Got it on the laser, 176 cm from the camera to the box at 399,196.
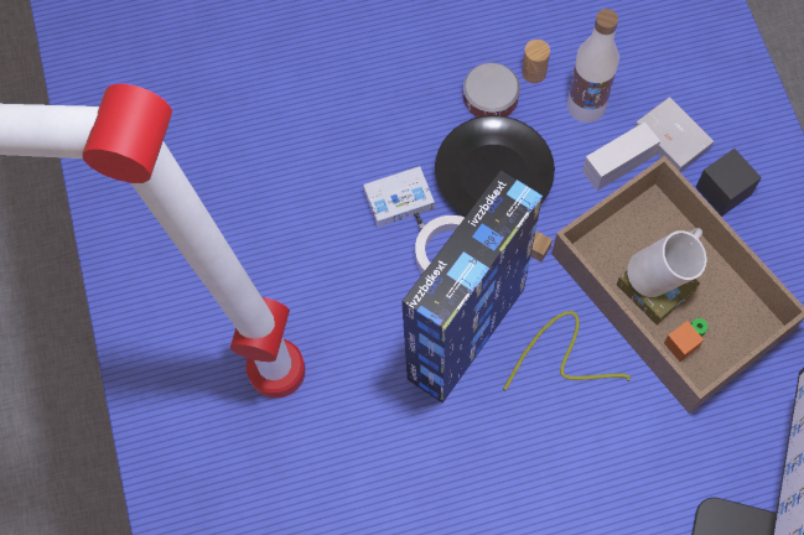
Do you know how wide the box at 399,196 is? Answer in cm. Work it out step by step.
Distance from the camera ≈ 176.0 cm (your figure)
Edges: (370, 206), (428, 186)
Span in pixels = √((428 − 370)² + (206 − 186)²) = 61 px
Focal length ≈ 1190 px
Physical span = distance from the camera × span in pixels ÷ focal length = 176.0 × 61 ÷ 1190 = 9.0 cm
